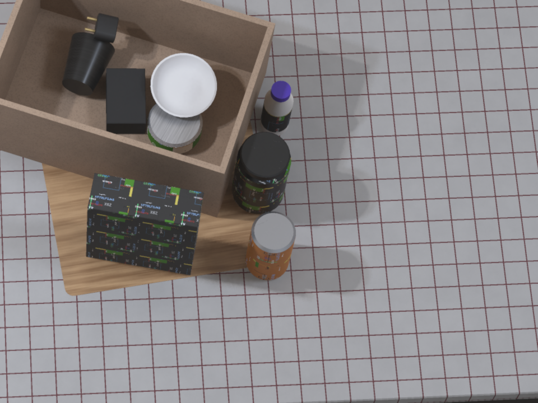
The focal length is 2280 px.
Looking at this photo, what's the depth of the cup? Somewhere near 3.5 m.
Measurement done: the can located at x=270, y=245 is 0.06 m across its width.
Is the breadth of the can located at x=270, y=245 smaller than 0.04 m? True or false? False.
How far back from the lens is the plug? 3.27 m from the camera.
